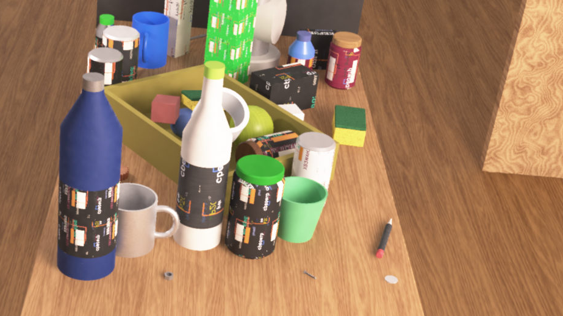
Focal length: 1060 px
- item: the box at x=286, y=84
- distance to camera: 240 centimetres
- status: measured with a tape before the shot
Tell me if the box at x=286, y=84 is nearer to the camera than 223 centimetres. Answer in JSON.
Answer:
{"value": false}
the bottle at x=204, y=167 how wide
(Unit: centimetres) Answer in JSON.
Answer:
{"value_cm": 8}
